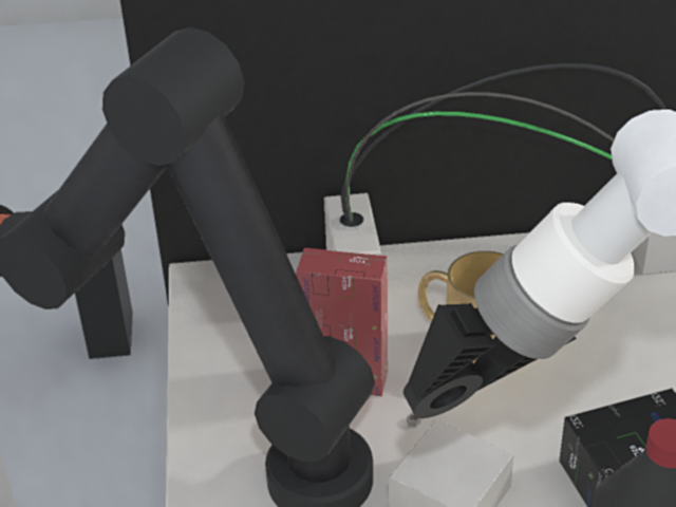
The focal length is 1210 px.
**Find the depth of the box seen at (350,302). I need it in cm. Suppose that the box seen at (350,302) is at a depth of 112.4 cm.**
112.4 cm

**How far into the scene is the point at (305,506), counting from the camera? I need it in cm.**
106.1 cm

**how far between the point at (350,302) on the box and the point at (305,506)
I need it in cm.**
19.1 cm

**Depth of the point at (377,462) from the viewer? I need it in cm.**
112.9 cm

